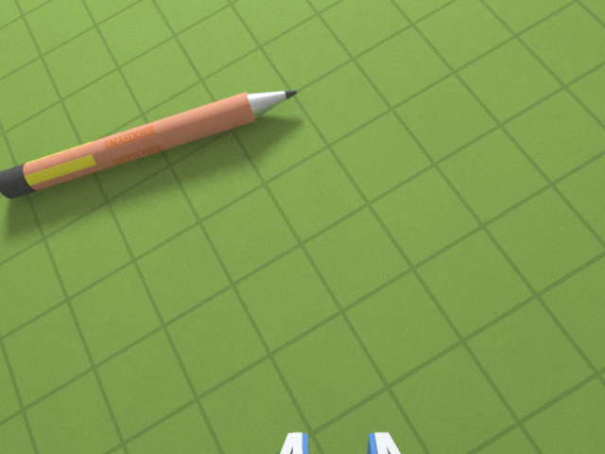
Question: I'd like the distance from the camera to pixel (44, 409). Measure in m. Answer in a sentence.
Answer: Pixel (44, 409) sits 0.214 metres from the camera.

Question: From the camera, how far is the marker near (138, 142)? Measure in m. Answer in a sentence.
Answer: Along the camera's viewing axis, the marker near (138, 142) is 0.235 metres out.

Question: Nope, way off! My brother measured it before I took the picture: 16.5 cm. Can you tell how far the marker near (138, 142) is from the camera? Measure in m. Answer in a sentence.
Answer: The distance from the camera to the marker near (138, 142) is 0.165 metres.

